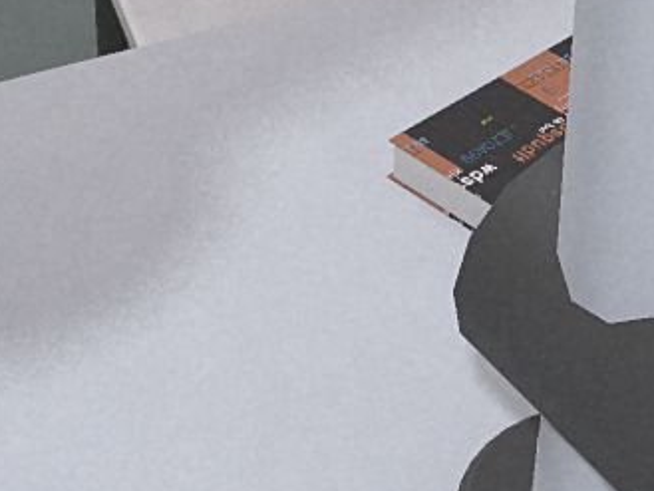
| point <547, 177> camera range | 0.647 meters. |
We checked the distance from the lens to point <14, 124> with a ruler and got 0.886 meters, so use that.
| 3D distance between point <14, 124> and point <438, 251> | 0.183 meters. |
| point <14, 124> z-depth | 0.886 meters. |
